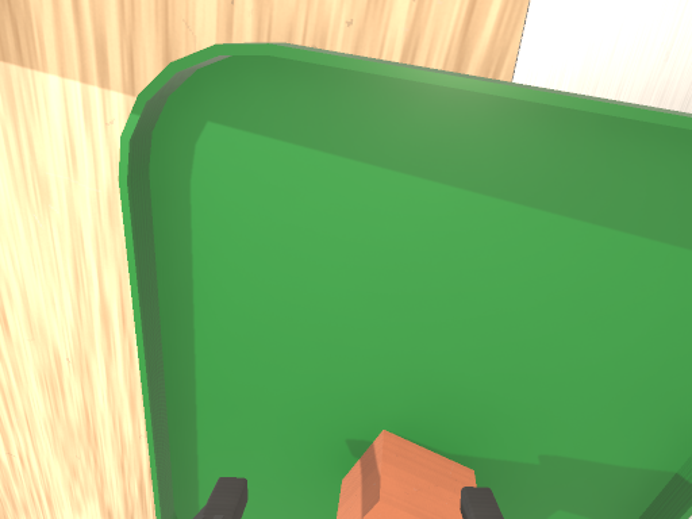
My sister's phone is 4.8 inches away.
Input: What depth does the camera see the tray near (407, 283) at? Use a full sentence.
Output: The camera is separated from the tray near (407, 283) by 5.1 inches.
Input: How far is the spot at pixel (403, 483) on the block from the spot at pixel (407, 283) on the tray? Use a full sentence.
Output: A straight line from the spot at pixel (403, 483) on the block to the spot at pixel (407, 283) on the tray would be 2.8 inches long.
